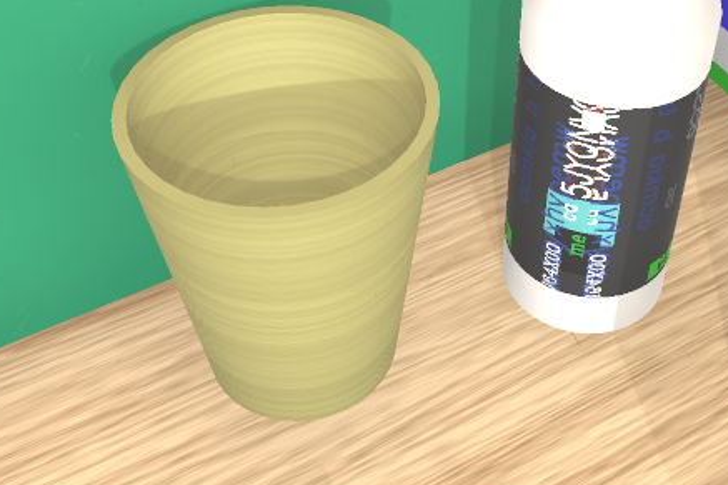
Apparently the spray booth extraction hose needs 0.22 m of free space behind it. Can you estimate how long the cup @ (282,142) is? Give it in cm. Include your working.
Depth ≈ 27.7 cm
Edges: (232, 11), (386, 370)
Size in pixels = sqrt((386 - 232)^2 + (370 - 11)^2) = 391 px
Focal length ≈ 1140 px
True size = depth * size in pixels / focal length = 27.7 * 391 / 1140 = 9.5 cm
